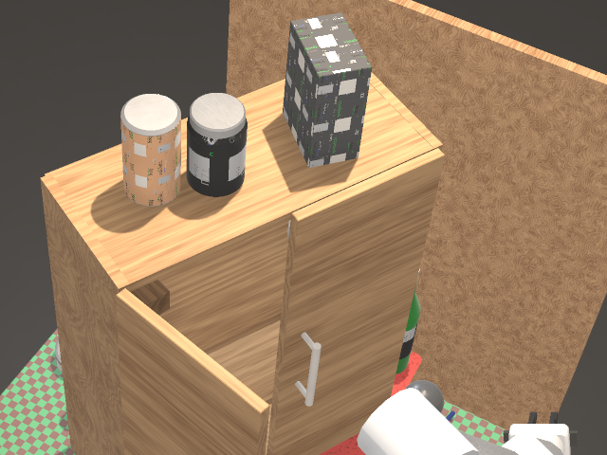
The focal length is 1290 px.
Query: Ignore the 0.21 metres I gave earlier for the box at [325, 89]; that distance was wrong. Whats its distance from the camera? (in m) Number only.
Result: 1.45
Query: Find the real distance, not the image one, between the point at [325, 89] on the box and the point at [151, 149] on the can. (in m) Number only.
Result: 0.21
